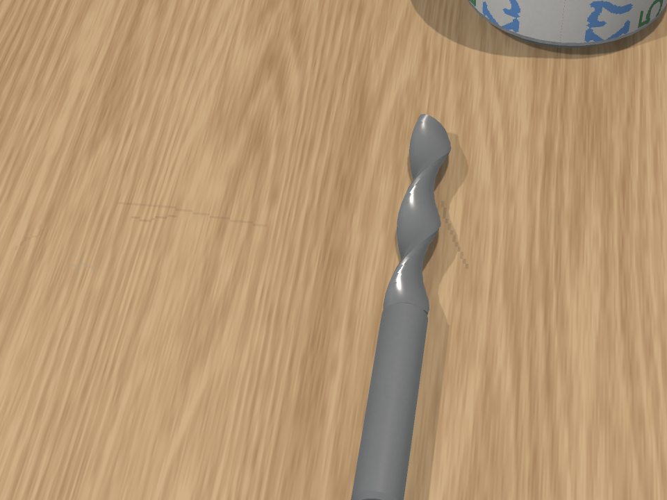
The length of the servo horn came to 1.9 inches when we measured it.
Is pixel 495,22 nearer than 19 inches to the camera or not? Yep.
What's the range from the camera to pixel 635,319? 10.6 inches.
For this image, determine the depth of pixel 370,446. 9.5 inches.
